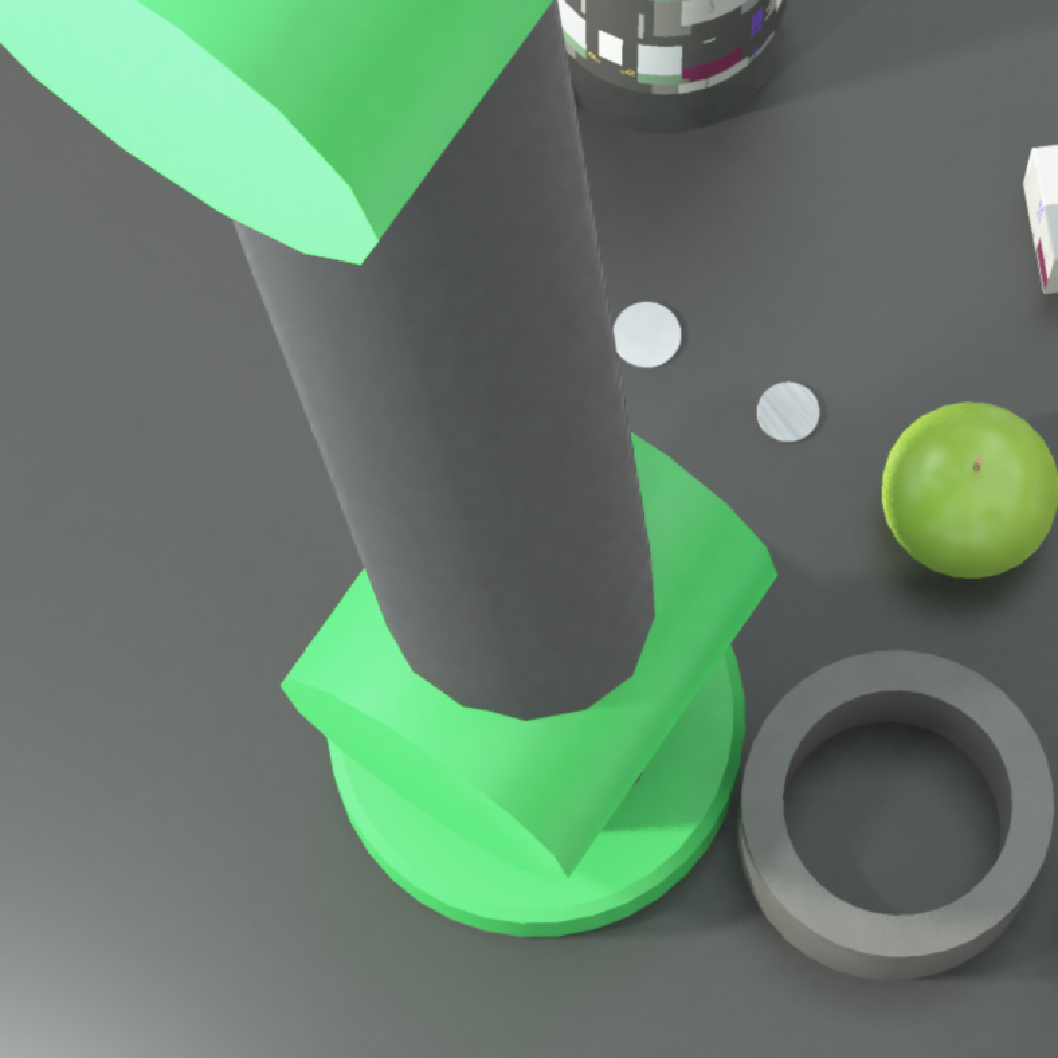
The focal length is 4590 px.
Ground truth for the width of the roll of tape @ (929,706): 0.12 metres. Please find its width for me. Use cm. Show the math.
Physical span ≈ 12.0 cm (your figure)
Answer: 12.0 cm
